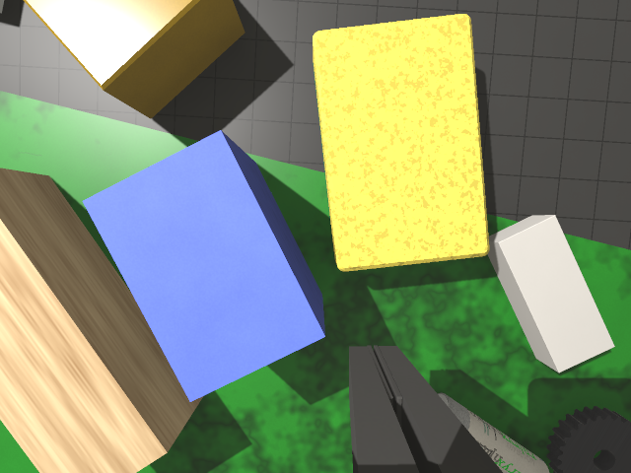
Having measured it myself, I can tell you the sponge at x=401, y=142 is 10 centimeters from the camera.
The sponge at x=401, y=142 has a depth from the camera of 10 centimeters.
